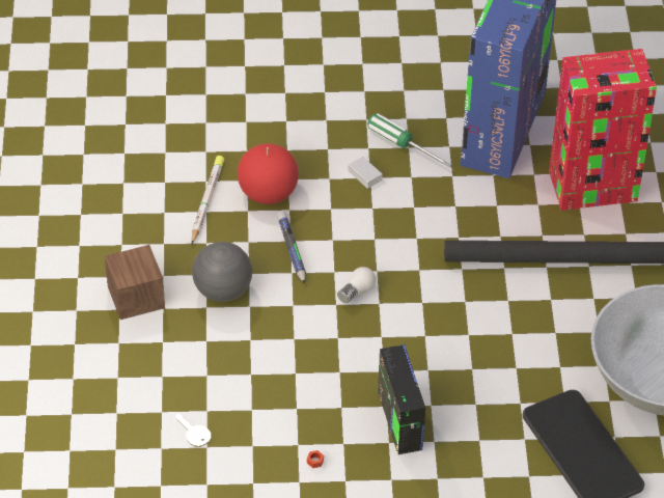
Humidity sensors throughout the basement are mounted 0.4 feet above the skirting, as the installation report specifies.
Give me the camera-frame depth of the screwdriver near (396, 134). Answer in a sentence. The camera is 8.6 feet from the screwdriver near (396, 134).
